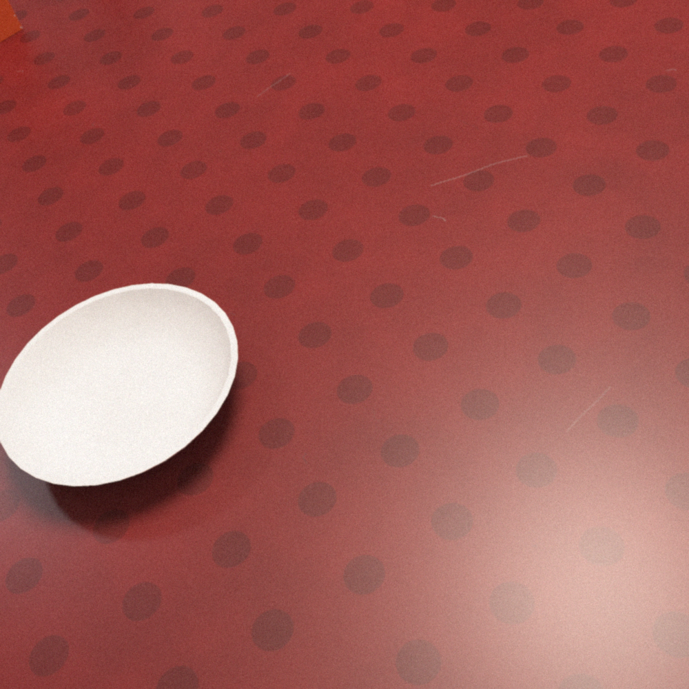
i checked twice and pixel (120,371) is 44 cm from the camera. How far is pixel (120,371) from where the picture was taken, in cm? 44 cm
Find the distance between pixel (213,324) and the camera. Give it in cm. Approximately 43 cm
